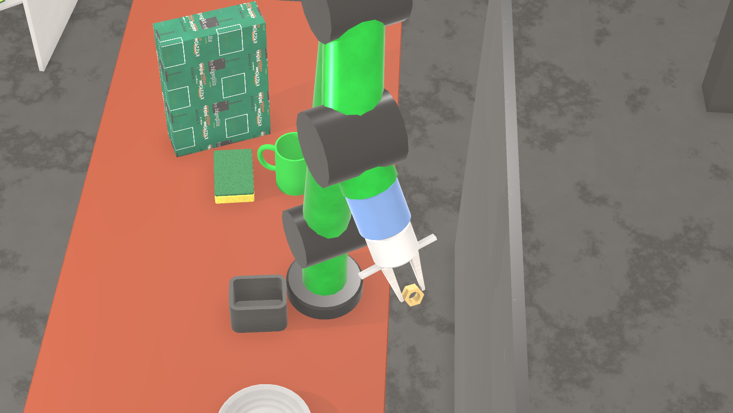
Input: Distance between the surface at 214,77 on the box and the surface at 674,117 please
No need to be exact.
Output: 6 ft
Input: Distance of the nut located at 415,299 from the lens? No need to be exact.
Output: 5 ft
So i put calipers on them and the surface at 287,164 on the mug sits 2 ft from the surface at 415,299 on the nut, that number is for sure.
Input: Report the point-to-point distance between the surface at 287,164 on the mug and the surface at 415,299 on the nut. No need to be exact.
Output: 2 ft
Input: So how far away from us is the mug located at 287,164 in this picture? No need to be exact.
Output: 7 ft
